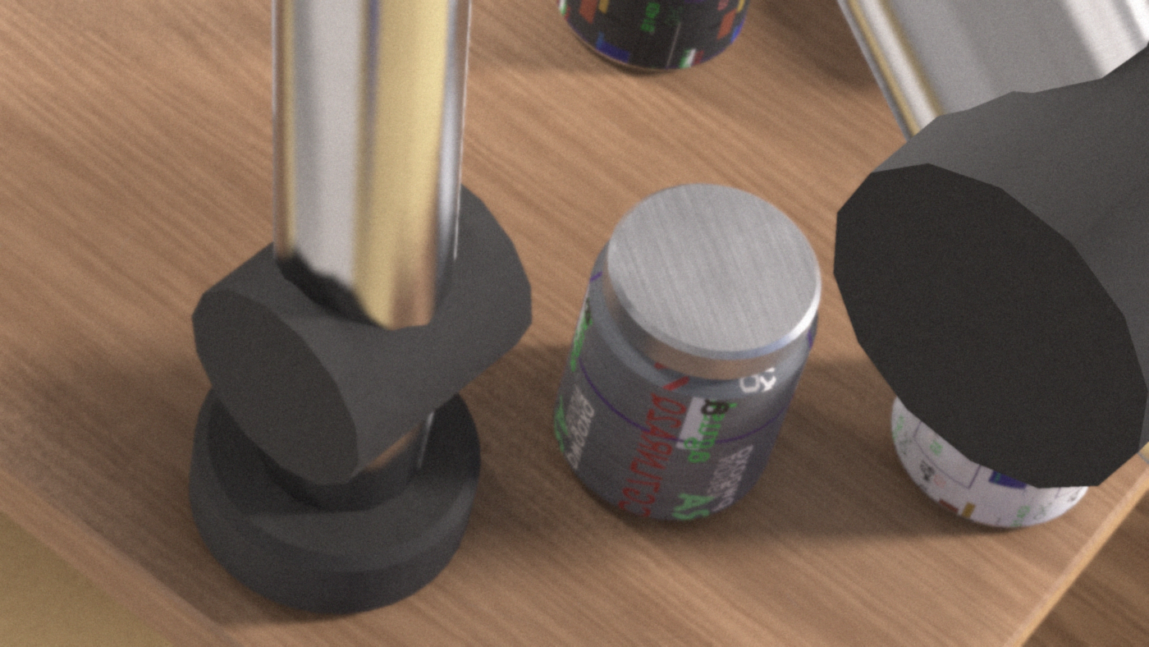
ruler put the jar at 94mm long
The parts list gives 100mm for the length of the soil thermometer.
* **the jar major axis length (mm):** 94
